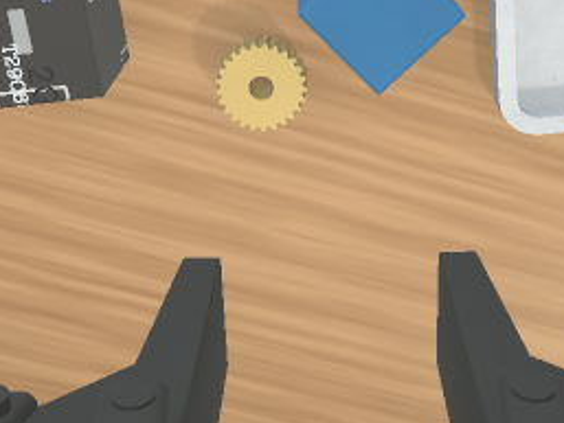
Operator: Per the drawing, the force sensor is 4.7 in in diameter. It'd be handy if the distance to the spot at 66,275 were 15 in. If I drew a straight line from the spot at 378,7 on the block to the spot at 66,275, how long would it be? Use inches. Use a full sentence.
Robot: A straight line from the spot at 378,7 on the block to the spot at 66,275 would be 6.8 in long.
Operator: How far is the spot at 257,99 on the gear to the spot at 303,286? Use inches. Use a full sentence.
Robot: Measured in 3D, the distance from the spot at 257,99 on the gear to the spot at 303,286 is 3.4 in.
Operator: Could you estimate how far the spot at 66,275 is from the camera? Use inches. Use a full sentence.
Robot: Relative to the camera, the spot at 66,275 sits at a depth of 15.2 in.
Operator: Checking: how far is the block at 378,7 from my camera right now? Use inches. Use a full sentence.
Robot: The camera is separated from the block at 378,7 by 11.7 in.
